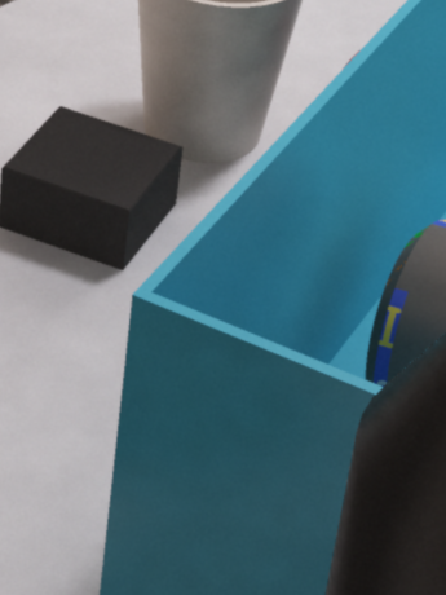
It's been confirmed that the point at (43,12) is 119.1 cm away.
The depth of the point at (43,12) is 119.1 cm.
